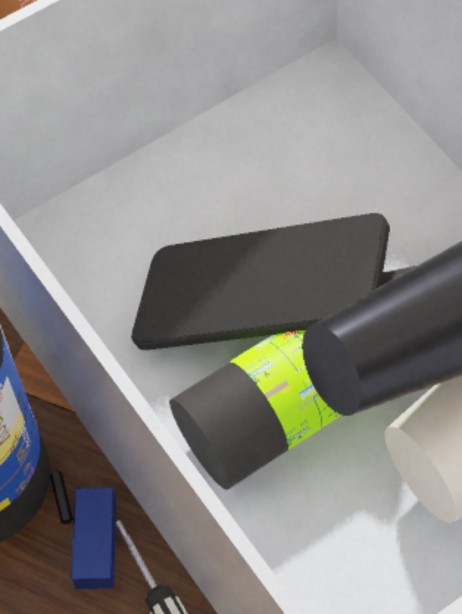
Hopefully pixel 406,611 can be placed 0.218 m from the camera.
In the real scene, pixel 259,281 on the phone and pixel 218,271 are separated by 0.033 m, point to point.
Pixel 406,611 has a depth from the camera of 0.77 m.
